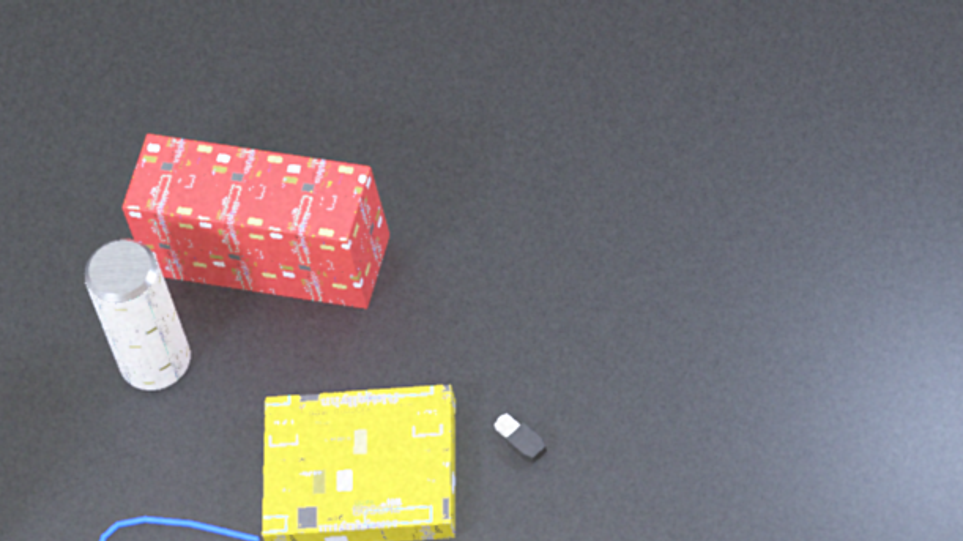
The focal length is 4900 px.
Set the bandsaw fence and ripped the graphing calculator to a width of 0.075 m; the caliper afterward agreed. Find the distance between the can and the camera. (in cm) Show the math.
Real size ≈ 5.1 cm
Endpoints: (104, 327), (171, 301)
Size in pixels = sqrt((171 - 104)^2 + (327 - 301)^2) = 72 px
Depth = focal length * real size / size in pixels = 4900 * 5.1 / 72 = 347.1 cm
